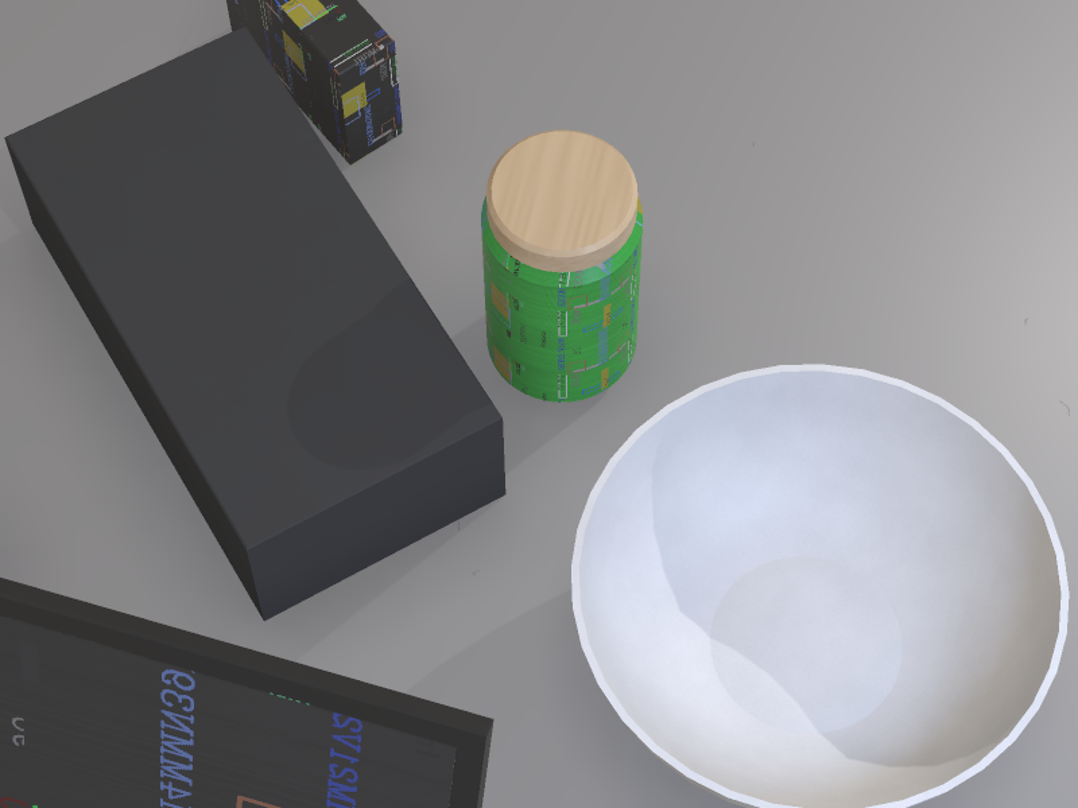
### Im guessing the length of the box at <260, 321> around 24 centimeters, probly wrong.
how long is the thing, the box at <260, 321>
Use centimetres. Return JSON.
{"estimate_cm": 22.8}

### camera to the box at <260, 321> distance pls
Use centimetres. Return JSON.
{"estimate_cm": 103.5}

